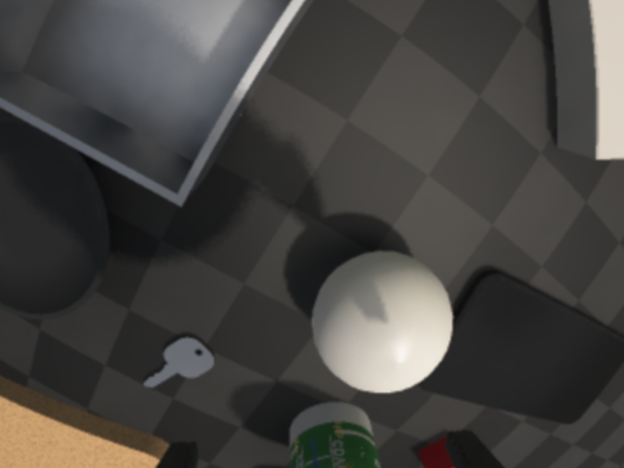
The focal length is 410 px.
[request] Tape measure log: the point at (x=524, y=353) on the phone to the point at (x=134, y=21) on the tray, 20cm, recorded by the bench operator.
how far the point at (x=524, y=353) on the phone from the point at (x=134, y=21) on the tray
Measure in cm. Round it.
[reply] 20cm.
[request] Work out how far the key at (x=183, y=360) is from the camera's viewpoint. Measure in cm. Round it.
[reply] 15cm.
